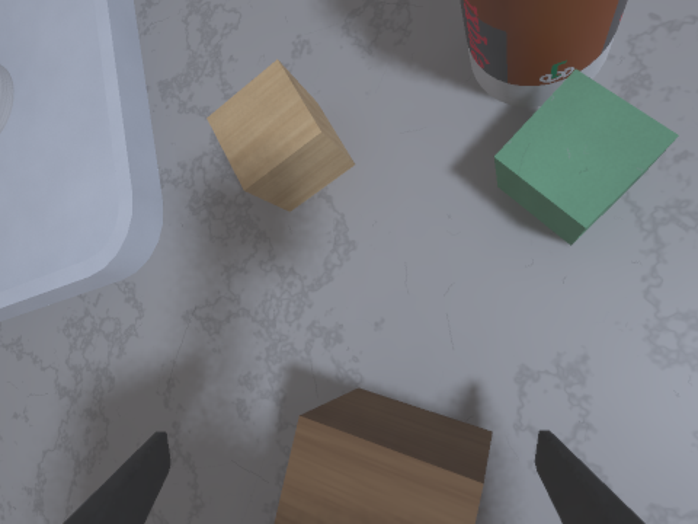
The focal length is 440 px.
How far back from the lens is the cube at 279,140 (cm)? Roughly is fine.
About 15cm.
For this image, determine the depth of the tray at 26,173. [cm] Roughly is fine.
About 23cm.
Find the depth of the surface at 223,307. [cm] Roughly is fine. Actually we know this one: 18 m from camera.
18 m can't be right. It looks like about 18cm.
